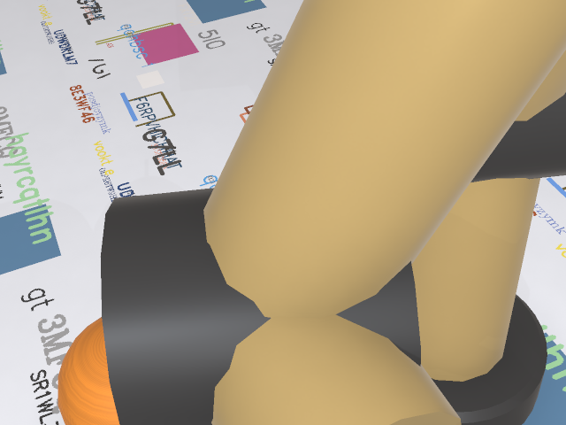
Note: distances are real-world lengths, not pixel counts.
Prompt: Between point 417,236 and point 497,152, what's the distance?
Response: 100 mm.

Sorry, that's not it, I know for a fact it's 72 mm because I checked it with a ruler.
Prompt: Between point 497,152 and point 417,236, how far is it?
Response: 72 mm.

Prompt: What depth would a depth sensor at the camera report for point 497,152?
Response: 215 mm.

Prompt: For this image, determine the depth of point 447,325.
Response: 276 mm.

